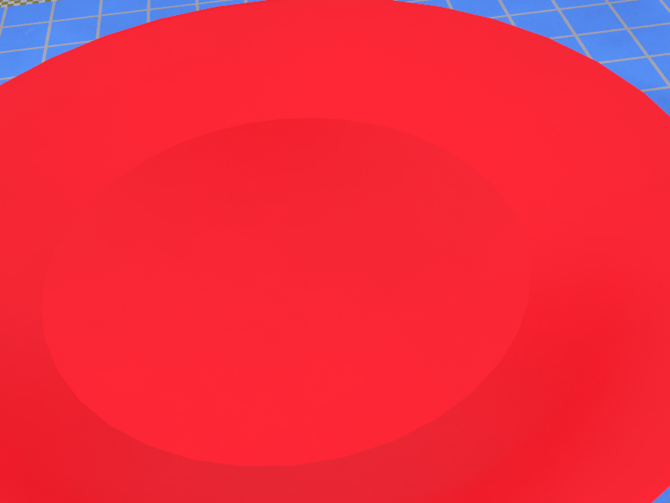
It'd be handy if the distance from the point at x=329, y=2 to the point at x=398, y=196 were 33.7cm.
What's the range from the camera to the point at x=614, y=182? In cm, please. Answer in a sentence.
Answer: I'd say 24.4cm.
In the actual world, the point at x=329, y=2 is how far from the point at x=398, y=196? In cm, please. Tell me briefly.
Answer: Roughly 8.9cm in a straight line.
